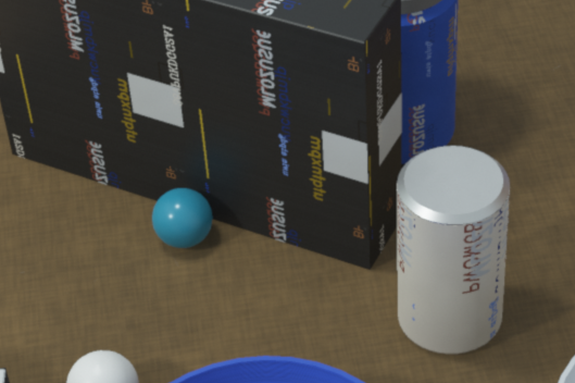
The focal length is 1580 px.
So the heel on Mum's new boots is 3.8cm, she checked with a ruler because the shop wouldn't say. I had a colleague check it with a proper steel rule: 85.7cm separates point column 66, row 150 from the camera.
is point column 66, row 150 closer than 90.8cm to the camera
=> Yes
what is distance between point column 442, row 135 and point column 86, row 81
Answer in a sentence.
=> A straight line from point column 442, row 135 to point column 86, row 81 would be 19.4cm long.
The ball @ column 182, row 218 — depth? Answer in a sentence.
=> The scene depth at the ball @ column 182, row 218 is 80.2cm.
